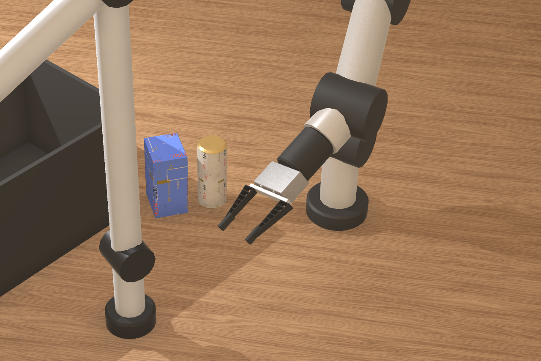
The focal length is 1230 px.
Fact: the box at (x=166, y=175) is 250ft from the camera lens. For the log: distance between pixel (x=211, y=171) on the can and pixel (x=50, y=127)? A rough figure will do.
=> 1ft
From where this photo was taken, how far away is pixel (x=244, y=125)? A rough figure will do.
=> 8ft
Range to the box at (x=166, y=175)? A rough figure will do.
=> I think there's been a mix-up: it looks like 7ft, not 250ft.
